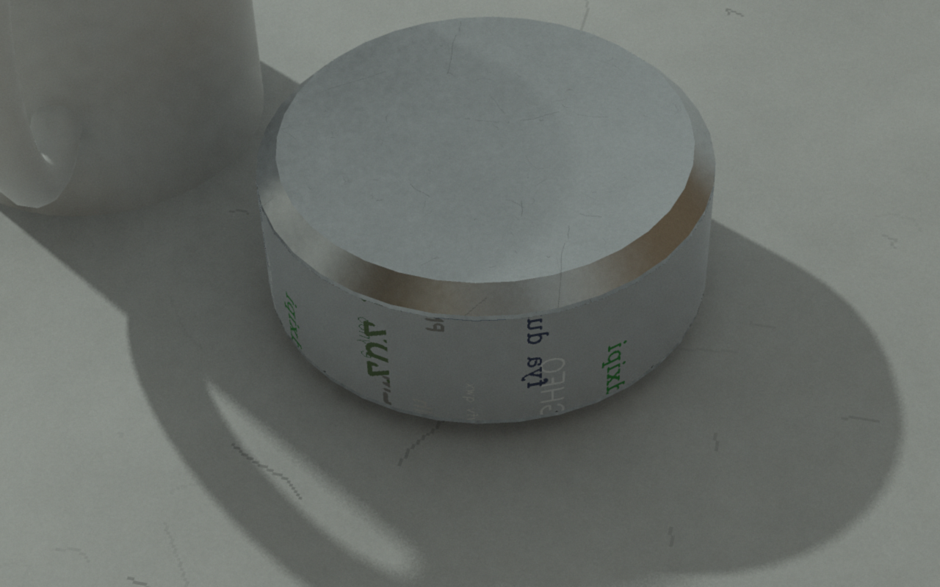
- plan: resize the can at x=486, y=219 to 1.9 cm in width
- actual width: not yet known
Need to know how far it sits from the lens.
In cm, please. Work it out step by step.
Real span ≈ 8.1 cm
Endpoints: (261, 220), (710, 220)
Apparent span = 710 - 261 = 449 px
Focal length ≈ 1880 px
Depth = focal length * real span / apparent span = 1880 * 8.1 / 449 = 33.9 cm
